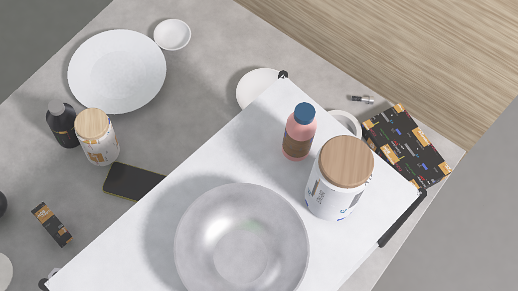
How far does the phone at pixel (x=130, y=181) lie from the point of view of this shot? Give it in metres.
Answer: Approx. 1.296 m
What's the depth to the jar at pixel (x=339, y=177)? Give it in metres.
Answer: Approx. 0.838 m
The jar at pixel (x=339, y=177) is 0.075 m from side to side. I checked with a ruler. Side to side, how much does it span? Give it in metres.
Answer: 0.075 m
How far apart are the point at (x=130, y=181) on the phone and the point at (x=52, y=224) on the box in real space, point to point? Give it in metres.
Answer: Approx. 0.183 m
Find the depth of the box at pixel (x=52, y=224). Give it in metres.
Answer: Approx. 1.175 m
